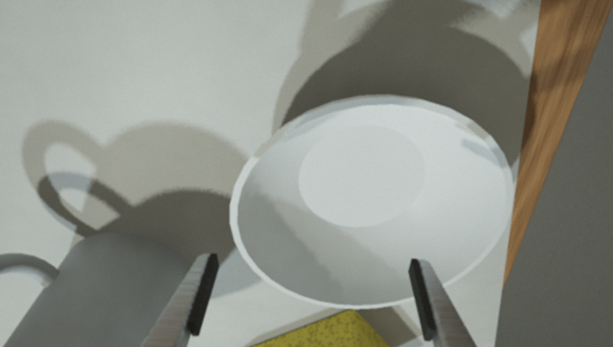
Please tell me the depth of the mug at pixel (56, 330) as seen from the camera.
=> 168 millimetres
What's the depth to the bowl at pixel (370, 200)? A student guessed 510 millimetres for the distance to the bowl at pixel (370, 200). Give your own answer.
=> 198 millimetres
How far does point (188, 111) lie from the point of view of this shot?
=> 173 millimetres
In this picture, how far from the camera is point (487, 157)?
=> 149 millimetres
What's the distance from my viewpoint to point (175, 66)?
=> 161 millimetres
